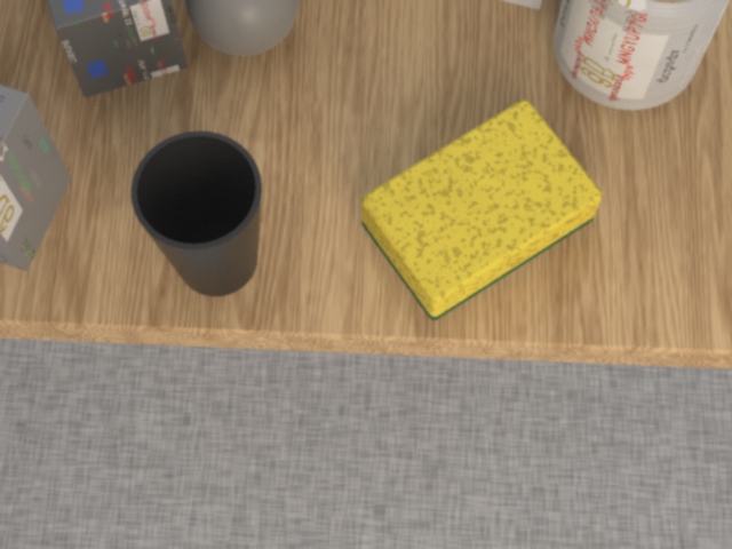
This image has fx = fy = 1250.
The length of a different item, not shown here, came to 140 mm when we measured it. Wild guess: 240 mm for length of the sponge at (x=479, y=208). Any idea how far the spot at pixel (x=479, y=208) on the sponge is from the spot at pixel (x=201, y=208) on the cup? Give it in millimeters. 155 mm
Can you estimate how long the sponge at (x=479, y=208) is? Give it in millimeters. 117 mm
